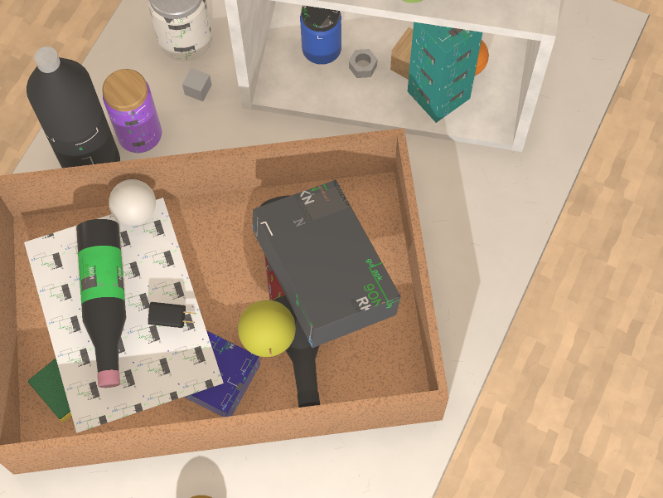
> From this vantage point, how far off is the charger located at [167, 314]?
Around 1.72 m.
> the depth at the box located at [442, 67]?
Close to 1.74 m.
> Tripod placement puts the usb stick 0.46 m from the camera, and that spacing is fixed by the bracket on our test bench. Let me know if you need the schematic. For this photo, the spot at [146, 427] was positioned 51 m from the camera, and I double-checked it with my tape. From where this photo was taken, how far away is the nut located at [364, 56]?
It's 1.93 m away.
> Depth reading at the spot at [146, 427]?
I think there's been a mix-up: it looks like 1.61 m, not 51 m.
